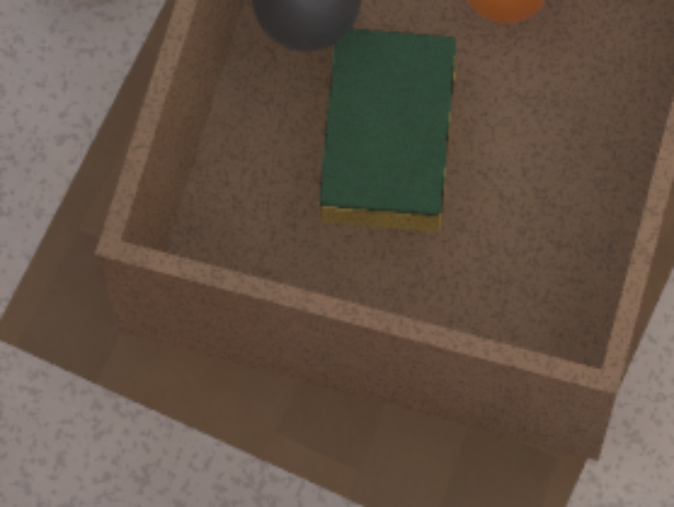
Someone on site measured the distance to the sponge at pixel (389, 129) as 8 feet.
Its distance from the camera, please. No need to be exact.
8 feet
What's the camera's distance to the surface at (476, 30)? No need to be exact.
8 feet
